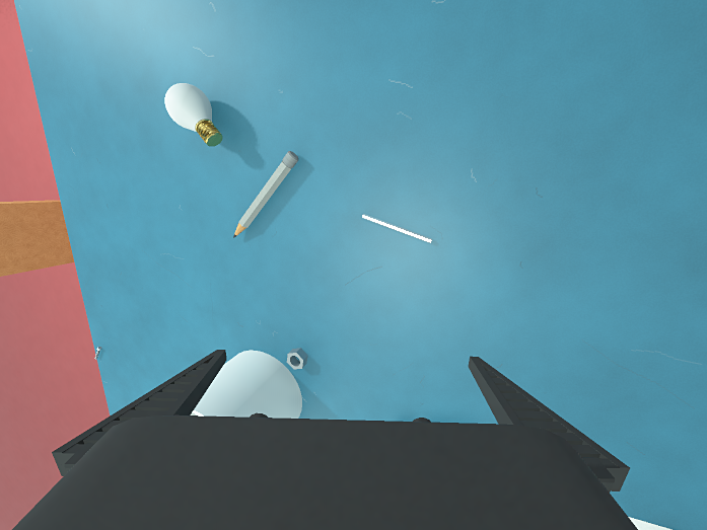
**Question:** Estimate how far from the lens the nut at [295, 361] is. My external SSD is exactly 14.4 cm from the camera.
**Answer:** 26.2 cm.

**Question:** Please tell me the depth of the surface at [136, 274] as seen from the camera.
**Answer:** 31.6 cm.

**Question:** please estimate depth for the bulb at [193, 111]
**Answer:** 20.9 cm.

